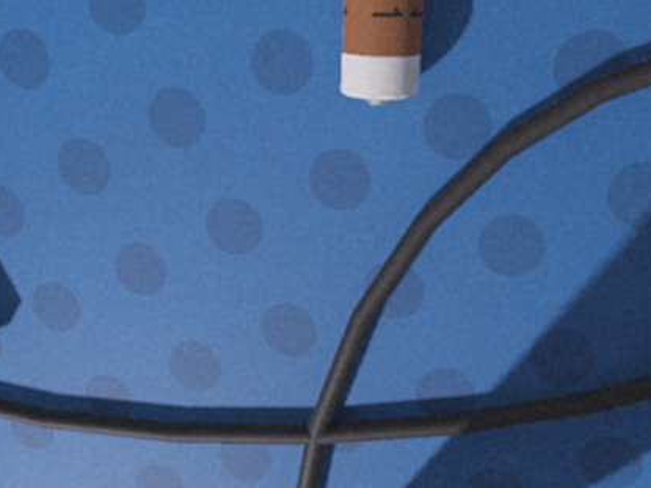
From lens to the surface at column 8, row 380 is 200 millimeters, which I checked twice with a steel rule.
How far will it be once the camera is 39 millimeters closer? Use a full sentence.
That comes to 161 millimeters.
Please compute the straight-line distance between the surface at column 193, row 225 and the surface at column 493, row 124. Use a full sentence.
The surface at column 193, row 225 and the surface at column 493, row 124 are 66 millimeters apart.
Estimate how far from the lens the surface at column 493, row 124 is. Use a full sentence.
The camera is separated from the surface at column 493, row 124 by 152 millimeters.
